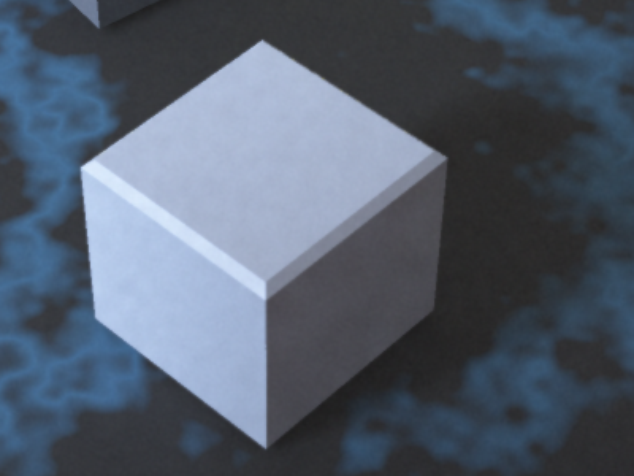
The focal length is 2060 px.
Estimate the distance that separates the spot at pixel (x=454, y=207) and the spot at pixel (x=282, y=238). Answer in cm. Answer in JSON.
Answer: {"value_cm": 4.8}
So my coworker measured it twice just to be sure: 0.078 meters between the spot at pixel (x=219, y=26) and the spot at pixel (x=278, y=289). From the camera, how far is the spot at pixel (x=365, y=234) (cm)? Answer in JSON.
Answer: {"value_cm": 22.6}
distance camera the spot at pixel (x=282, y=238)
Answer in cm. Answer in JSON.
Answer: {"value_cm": 22.1}
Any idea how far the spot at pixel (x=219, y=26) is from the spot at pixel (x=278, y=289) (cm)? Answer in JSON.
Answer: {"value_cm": 7.8}
